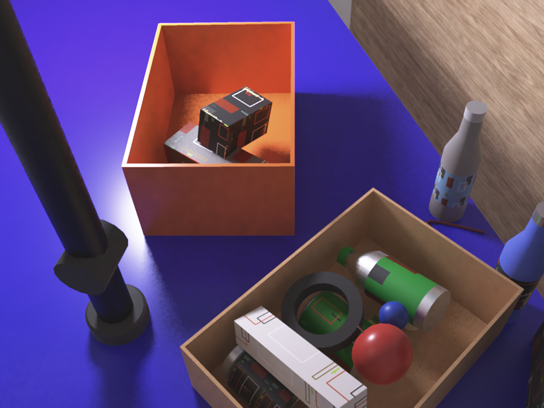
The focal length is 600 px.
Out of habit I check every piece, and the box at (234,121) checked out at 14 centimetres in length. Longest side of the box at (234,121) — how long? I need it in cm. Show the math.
Actual size ≈ 14.0 cm (given)
Answer: 14.0 cm
